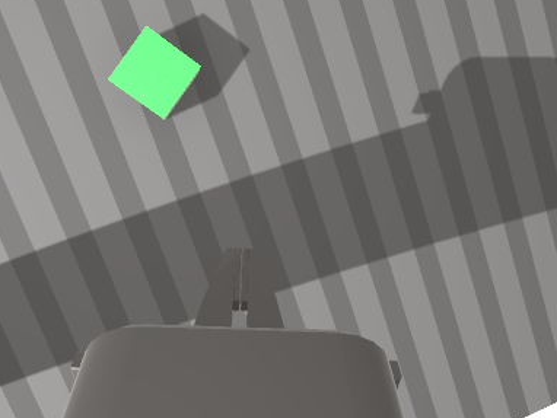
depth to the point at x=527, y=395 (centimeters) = 44
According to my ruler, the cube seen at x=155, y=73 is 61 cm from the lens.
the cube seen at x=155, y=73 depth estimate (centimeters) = 61
